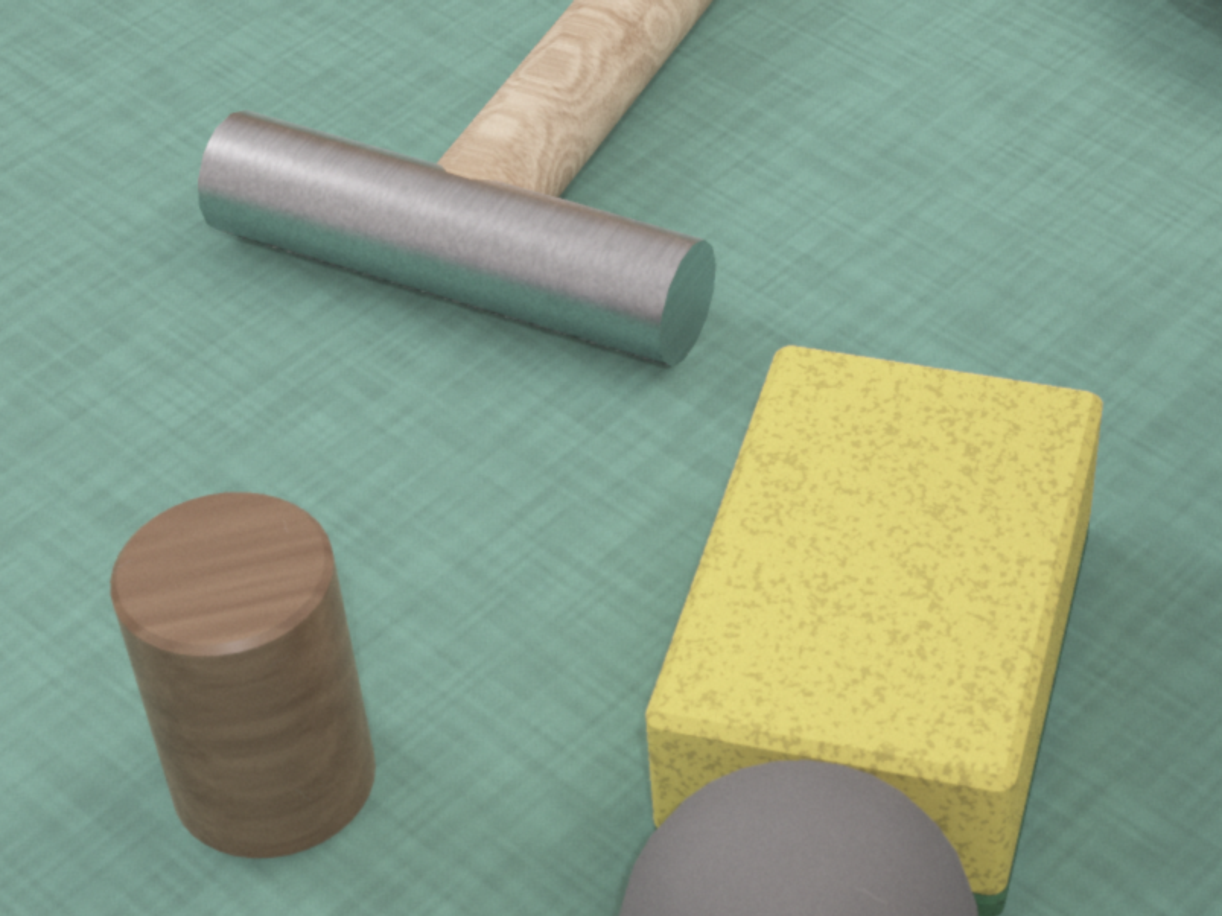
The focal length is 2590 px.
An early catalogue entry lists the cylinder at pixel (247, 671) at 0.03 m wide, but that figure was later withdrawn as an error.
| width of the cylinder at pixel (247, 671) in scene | 0.04 m |
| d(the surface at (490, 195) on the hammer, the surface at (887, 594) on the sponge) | 0.15 m |
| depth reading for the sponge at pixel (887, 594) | 0.44 m |
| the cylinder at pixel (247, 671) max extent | 0.07 m |
